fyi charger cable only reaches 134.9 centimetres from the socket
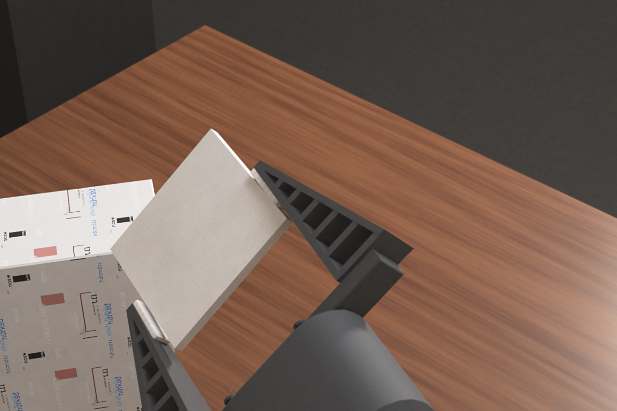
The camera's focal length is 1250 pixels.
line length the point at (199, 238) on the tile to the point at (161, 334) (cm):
3.8
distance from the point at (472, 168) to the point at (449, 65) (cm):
167.7
